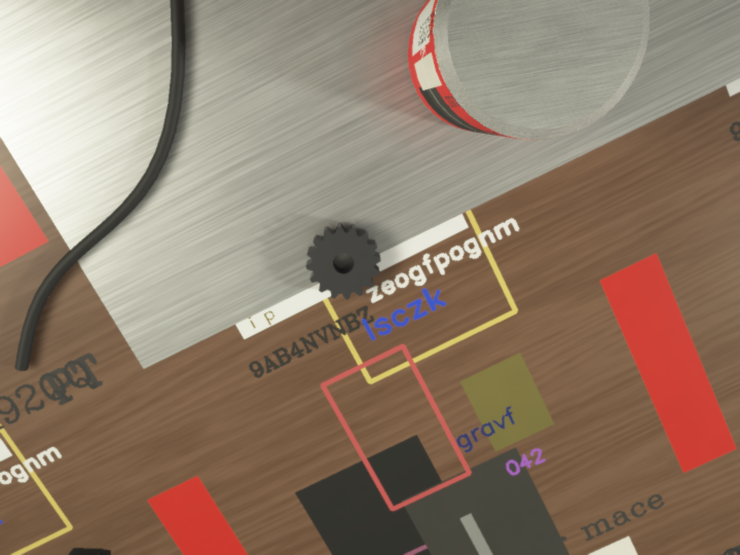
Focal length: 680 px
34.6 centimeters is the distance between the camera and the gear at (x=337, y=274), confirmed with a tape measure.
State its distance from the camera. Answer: 34.6 centimeters.
